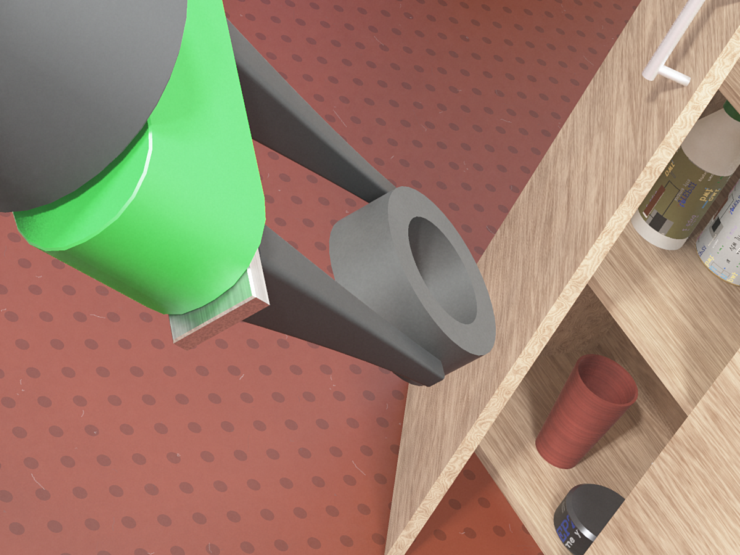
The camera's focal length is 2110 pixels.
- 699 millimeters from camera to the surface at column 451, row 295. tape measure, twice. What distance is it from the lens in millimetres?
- 699 millimeters
